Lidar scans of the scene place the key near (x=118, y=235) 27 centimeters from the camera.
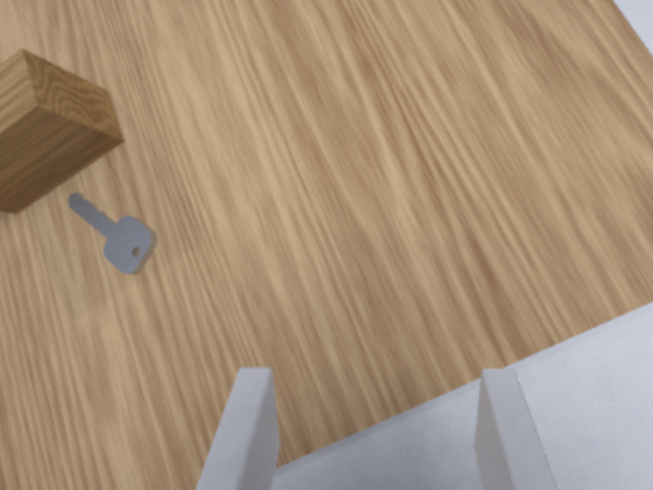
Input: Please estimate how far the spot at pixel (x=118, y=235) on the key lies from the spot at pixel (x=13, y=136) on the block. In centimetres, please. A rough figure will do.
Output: 6 centimeters
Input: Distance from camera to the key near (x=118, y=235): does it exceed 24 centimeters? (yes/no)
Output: Yes
